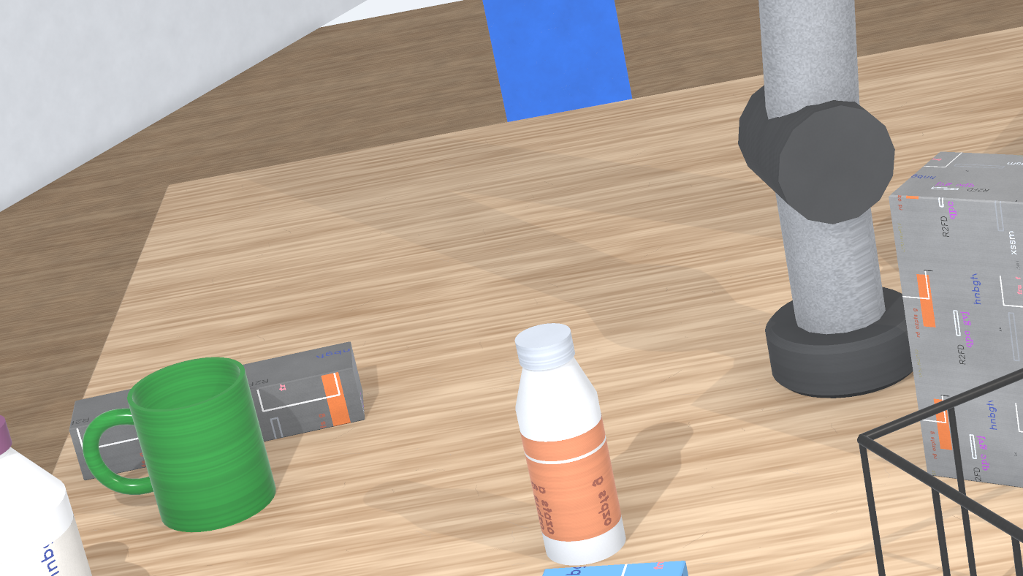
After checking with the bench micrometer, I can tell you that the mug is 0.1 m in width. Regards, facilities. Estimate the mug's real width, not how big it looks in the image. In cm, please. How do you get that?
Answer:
True size = 10.0 cm (from the question)
No estimate is needed, so the answer is 10.0 cm.
